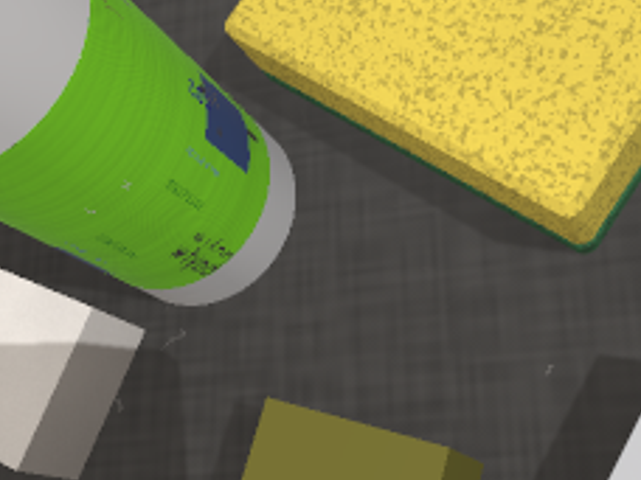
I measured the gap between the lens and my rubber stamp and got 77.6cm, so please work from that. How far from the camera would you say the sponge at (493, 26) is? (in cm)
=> It's roughly 20.2 centimetres from the lens.
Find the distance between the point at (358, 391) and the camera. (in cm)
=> The camera is 21.8 centimetres from the point at (358, 391).
